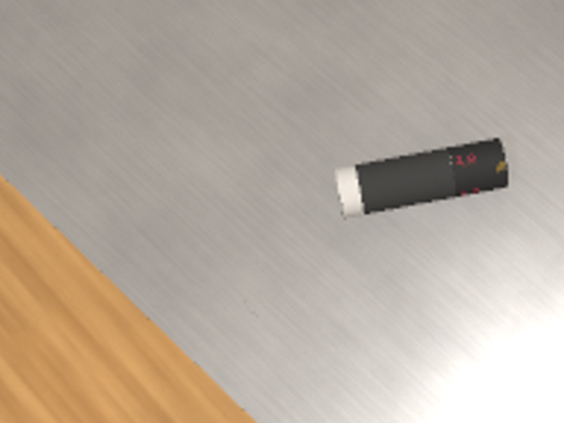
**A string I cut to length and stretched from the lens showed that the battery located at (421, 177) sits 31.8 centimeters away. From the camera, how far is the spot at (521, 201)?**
32.7 centimeters

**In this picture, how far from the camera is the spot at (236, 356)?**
32 centimeters

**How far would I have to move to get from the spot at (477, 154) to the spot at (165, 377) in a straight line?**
12.4 centimeters

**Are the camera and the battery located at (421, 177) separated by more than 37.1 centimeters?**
no

